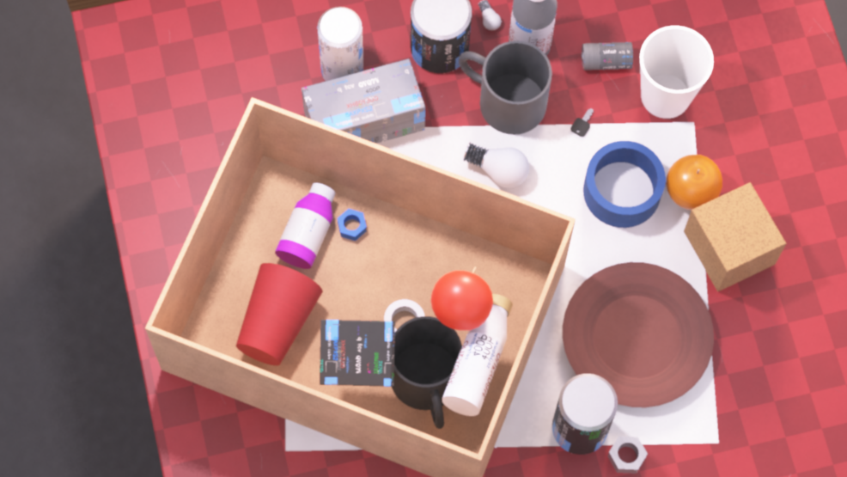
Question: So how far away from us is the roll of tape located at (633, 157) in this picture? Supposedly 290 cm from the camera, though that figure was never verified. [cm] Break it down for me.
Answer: Actual span: about 9.4 cm
Edges: (585, 171), (660, 196)
Span in the image = sqrt((660 - 585)^2 + (196 - 171)^2) = 79 px
Focal length: about 2110 px
Depth = focal length * actual span / span in the image = 2110 * 9.4 / 79 = 251.1 cm
